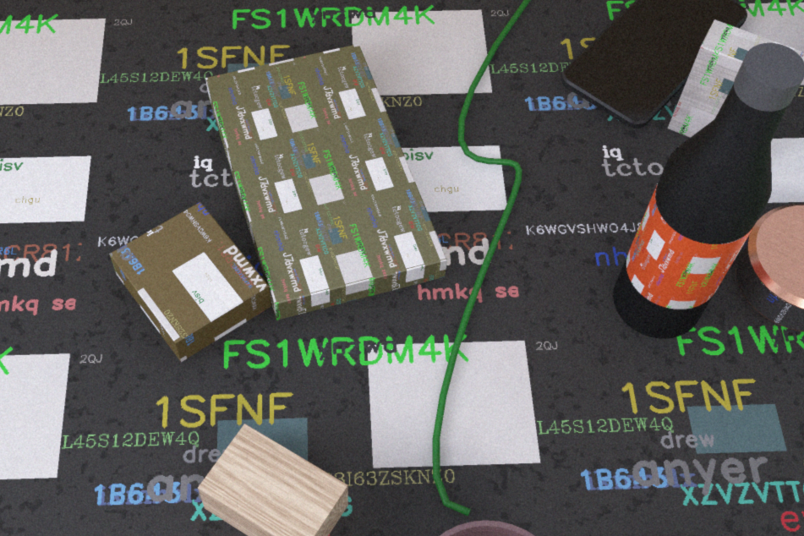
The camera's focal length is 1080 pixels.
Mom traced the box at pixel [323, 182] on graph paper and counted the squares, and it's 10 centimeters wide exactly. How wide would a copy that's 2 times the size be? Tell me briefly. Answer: That would be 20 centimeters.
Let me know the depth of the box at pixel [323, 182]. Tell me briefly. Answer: 62.5 centimeters.
